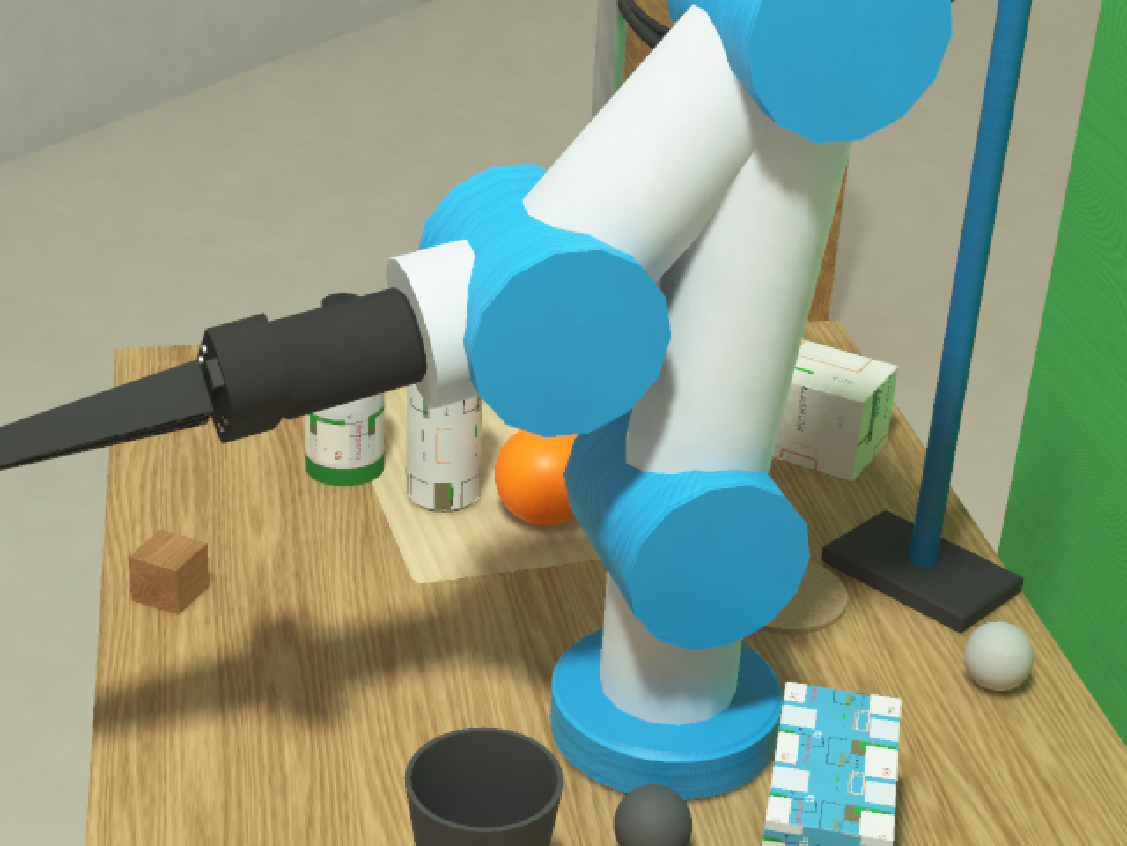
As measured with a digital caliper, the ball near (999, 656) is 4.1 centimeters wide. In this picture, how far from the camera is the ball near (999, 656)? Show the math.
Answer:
Physical size ≈ 4.1 cm (as stated)
Endpoints: (964, 656), (1032, 656)
Size in pixels = 1032 - 964 = 68 px
Focal length ≈ 1890 px
Distance from the camera = focal length * physical size / size in pixels = 1890 * 4.1 / 68 = 114.0 cm
